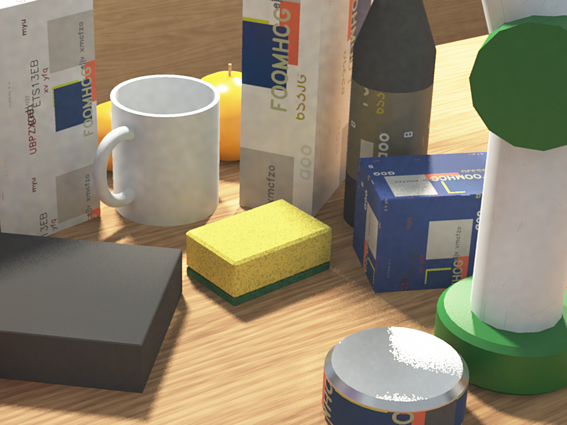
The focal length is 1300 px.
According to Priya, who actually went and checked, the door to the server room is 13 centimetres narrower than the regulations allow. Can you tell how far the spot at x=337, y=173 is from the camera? It's about 103.1 centimetres away.
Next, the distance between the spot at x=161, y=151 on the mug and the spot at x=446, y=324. roughly 26.2 centimetres
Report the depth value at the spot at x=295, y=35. Its depth is about 92.6 centimetres.
